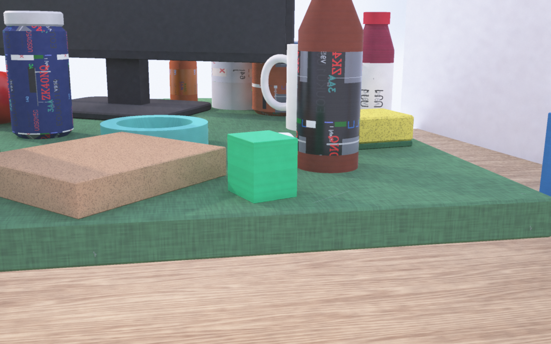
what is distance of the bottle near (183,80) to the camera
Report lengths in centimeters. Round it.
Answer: About 93 cm.
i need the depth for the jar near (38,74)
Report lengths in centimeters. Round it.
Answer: About 62 cm.
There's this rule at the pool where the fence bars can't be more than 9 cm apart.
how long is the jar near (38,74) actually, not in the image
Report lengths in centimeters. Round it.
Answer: About 13 cm.
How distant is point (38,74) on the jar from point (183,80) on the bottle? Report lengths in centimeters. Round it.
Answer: About 34 cm.
